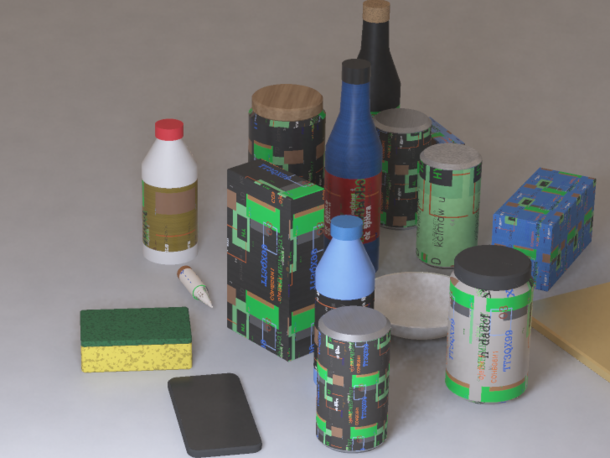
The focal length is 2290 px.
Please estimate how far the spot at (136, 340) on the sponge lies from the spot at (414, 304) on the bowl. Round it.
0.3m

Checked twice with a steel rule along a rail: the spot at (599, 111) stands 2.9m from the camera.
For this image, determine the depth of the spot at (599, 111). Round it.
2.9m

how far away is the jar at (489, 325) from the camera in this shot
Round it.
2.2m

